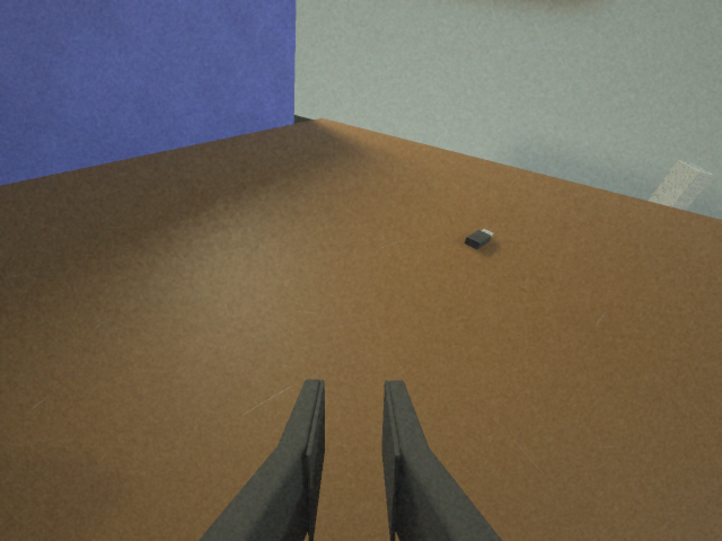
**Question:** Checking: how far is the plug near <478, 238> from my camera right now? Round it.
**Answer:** 13 inches.

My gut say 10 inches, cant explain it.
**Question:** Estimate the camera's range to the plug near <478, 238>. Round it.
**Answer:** 13 inches.

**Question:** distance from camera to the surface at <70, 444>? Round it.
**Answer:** 5 inches.

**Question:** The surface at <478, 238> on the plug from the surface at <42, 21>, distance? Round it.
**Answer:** 21 inches.

